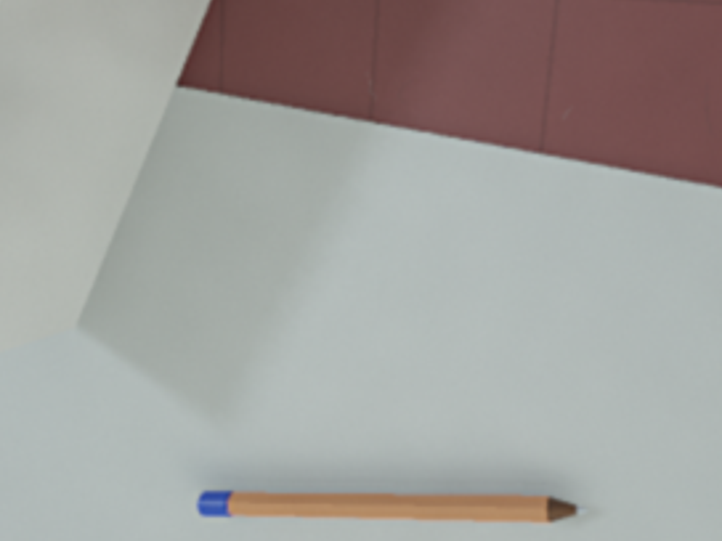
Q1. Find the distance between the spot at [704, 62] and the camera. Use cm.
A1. approx. 19.4 cm

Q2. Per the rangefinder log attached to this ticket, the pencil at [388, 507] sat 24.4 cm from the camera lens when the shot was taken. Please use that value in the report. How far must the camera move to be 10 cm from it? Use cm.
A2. 14.4 cm

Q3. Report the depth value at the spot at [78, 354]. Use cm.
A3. approx. 29.4 cm

